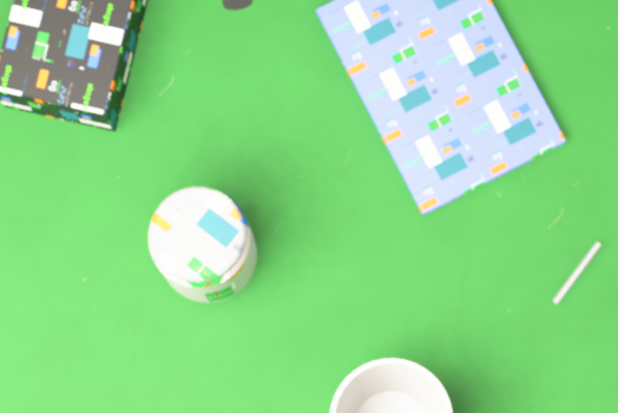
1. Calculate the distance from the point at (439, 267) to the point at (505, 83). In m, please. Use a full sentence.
Between the point at (439, 267) and the point at (505, 83), the distance is 0.15 m.
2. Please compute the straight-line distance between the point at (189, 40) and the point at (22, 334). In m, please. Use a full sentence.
Taking depth into account, the point at (189, 40) and the point at (22, 334) are 0.26 m apart.
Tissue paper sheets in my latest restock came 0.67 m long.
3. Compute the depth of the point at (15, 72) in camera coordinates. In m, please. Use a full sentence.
The range from the camera to the point at (15, 72) is 1.76 m.
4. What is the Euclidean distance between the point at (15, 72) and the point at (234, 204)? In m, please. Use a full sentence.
The direct distance between the point at (15, 72) and the point at (234, 204) works out to 0.2 m.
